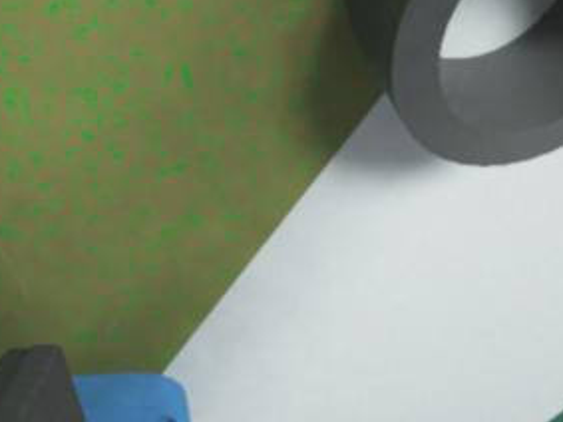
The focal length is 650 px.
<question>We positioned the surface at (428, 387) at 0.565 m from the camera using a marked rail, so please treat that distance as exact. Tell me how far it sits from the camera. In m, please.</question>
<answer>0.565 m</answer>
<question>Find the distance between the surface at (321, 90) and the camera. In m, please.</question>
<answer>0.308 m</answer>
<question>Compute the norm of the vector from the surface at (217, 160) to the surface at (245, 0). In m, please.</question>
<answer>0.083 m</answer>
